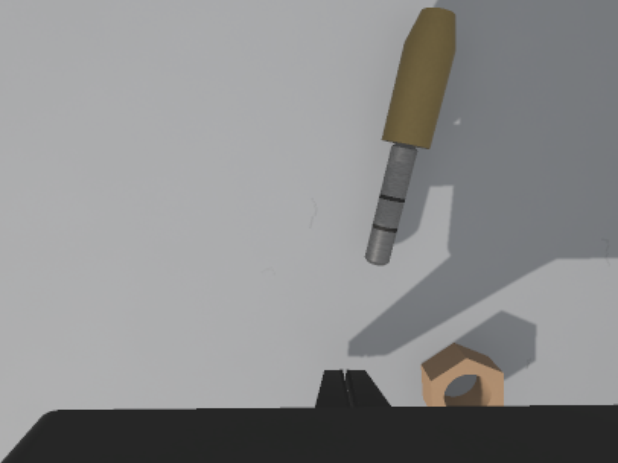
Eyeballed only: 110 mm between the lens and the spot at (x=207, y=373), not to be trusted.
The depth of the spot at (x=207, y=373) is 130 mm.
